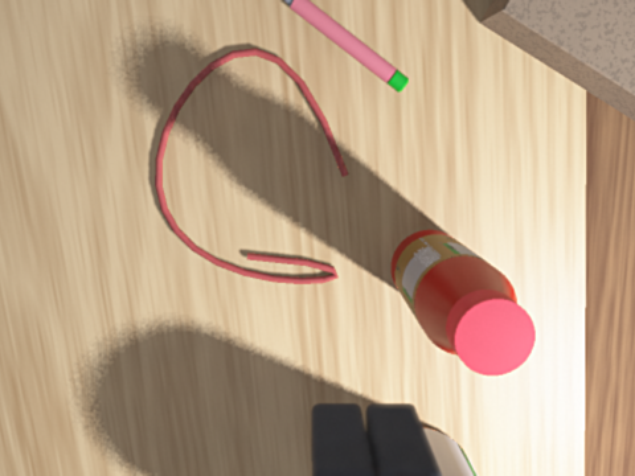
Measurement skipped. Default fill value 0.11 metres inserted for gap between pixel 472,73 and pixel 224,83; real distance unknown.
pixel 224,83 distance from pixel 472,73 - 0.13 metres
